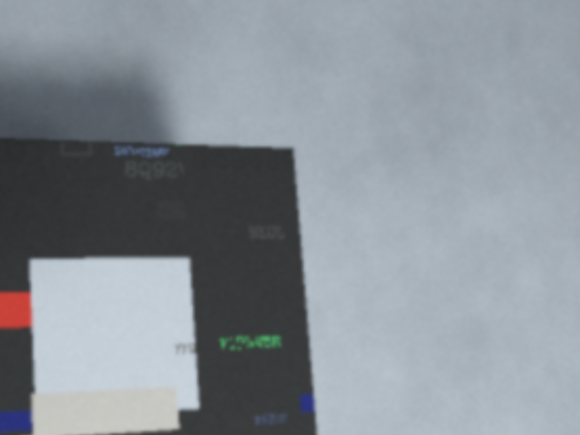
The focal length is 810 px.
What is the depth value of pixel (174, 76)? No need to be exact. 11in
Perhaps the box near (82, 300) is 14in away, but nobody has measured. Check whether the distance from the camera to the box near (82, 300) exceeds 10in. no
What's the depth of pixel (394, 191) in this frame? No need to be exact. 13in
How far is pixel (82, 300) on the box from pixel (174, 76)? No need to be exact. 5in
